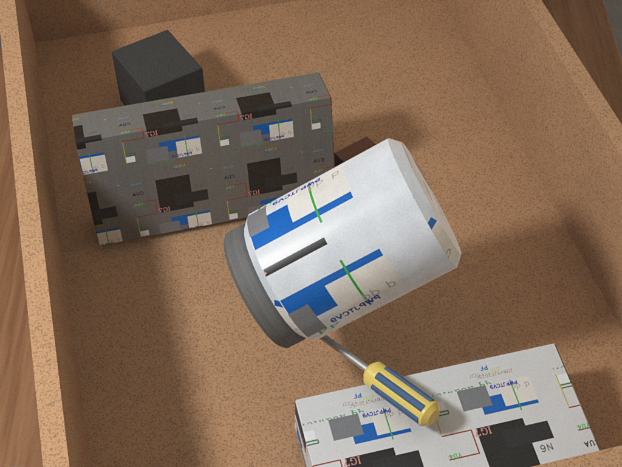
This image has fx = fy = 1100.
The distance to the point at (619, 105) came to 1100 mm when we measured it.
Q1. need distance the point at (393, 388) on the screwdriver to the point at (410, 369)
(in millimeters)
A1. 108 mm

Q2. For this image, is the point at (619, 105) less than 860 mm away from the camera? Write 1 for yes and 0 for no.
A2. 0

